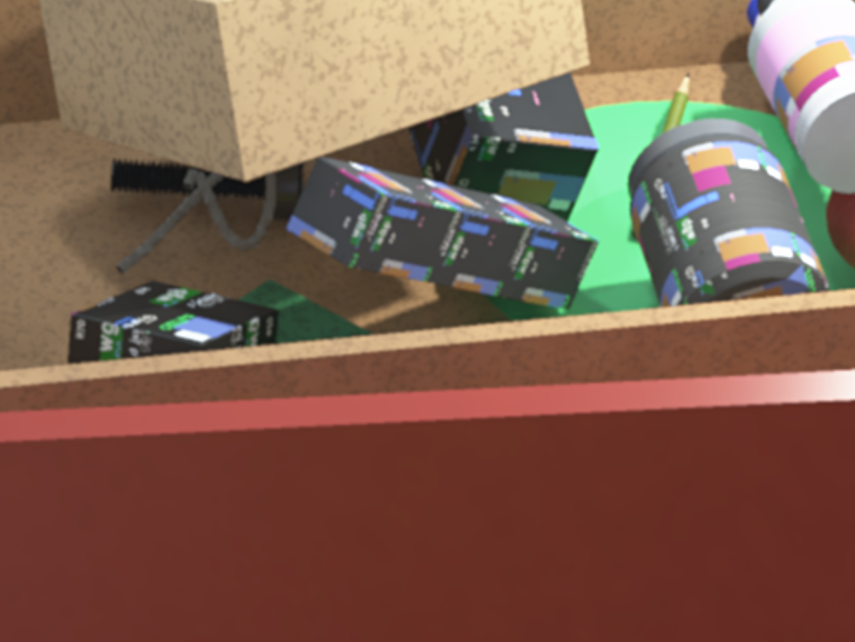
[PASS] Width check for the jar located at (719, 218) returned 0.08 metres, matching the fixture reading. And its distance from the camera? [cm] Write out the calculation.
Real size ≈ 8.0 cm (your figure)
Opposite edges: (641, 248), (792, 194)
Apparent size = √((792 − 641)² + (248 − 194)²) = 160 px
Focal length ≈ 3910 px
Depth = focal length × real size ÷ apparent size = 3910 × 8.0 ÷ 160 = 195.5 cm
